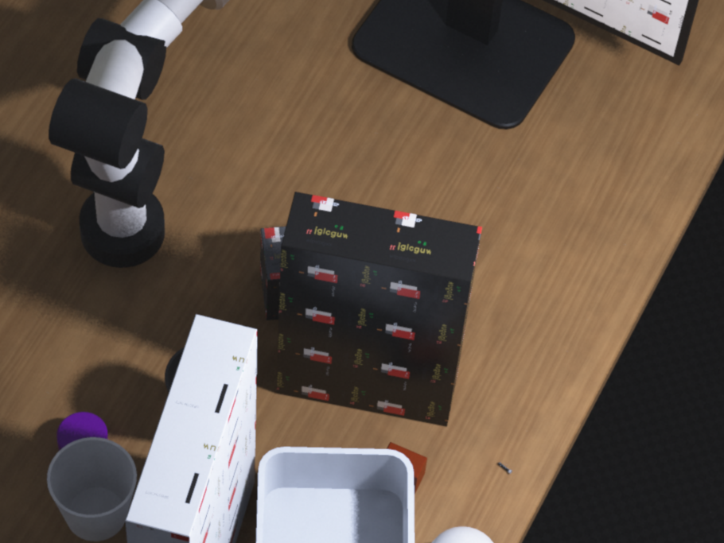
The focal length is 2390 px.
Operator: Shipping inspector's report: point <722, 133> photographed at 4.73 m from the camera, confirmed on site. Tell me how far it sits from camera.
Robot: 4.73 m
